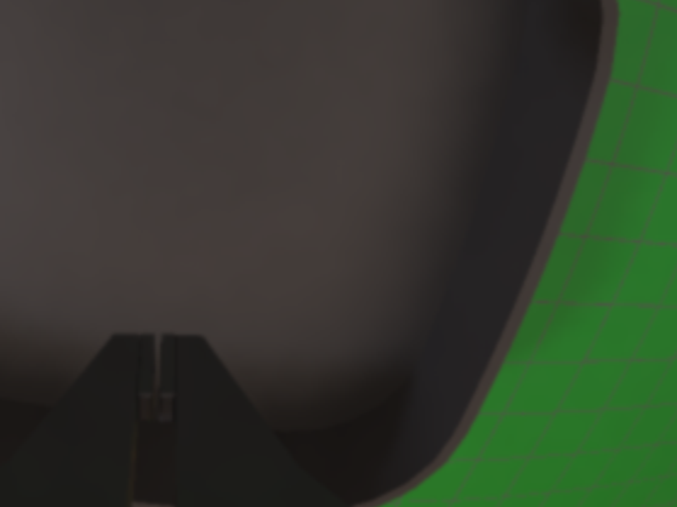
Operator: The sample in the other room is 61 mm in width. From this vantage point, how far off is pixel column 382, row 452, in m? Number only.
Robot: 0.221
